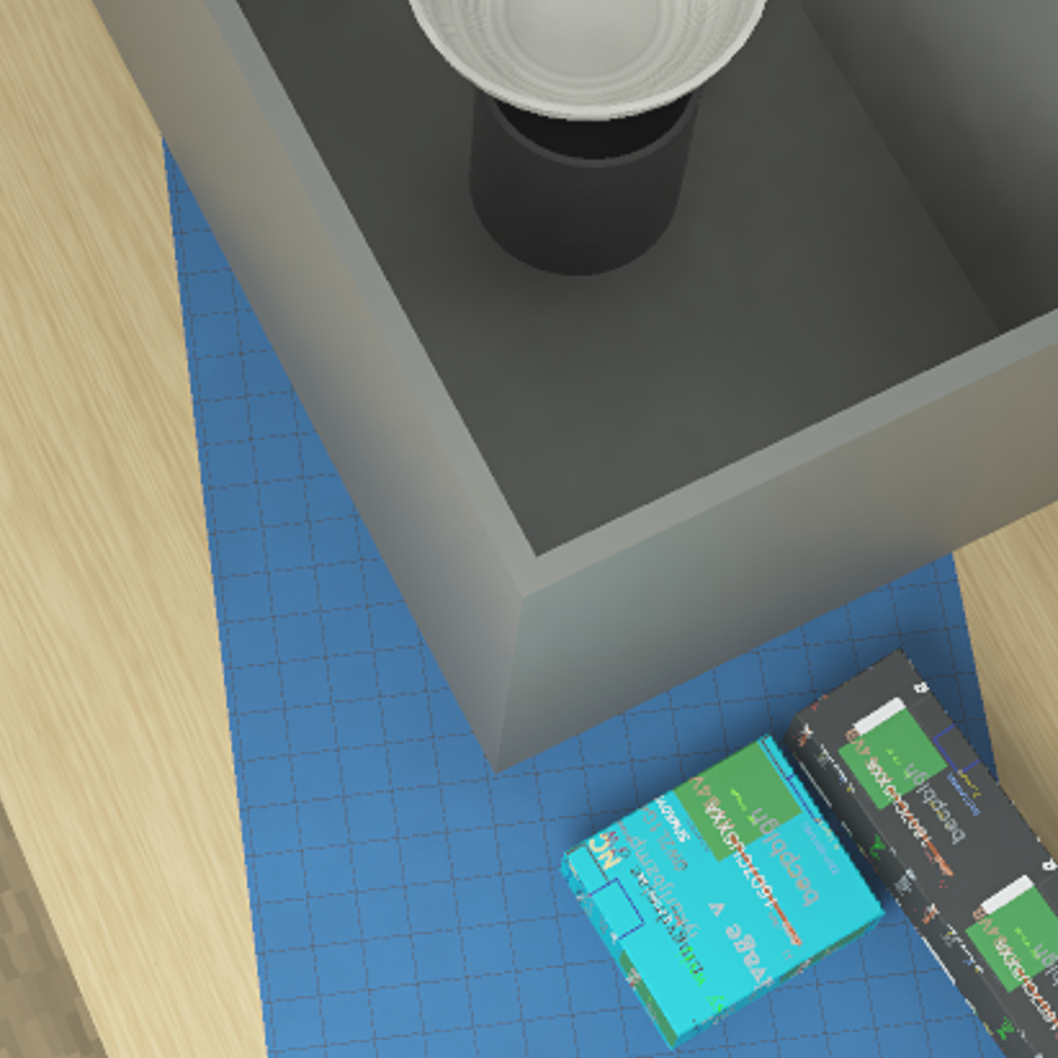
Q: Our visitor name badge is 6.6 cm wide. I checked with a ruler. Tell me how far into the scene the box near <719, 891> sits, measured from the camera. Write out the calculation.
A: Actual size ≈ 8.8 cm
Opposite edges: (613, 954), (827, 825)
Apparent size = √((827 − 613)² + (954 − 825)²) = 250 px
Focal length ≈ 3380 px
Depth = focal length × actual size ÷ apparent size = 3380 × 8.8 ÷ 250 = 119.0 cm
